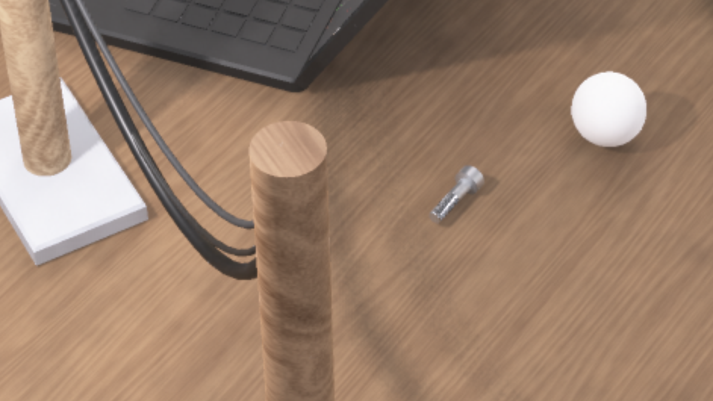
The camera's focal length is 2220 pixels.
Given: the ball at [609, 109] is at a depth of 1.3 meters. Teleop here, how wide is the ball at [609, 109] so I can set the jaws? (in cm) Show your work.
Depth ≈ 130.0 cm (your figure)
Endpoints: (572, 109), (645, 109)
Apparent span = 645 − 572 = 73 px
Physical span = depth × apparent span / focal length = 130.0 × 73 / 2220 = 4.3 cm
